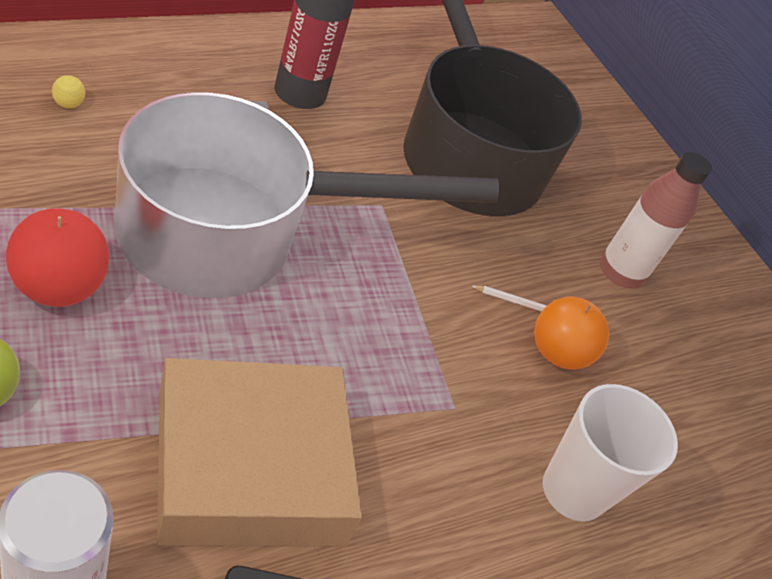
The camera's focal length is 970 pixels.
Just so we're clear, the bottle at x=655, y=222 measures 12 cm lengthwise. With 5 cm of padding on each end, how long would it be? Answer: 22 cm
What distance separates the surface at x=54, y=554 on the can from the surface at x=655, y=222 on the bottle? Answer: Around 48.1 cm
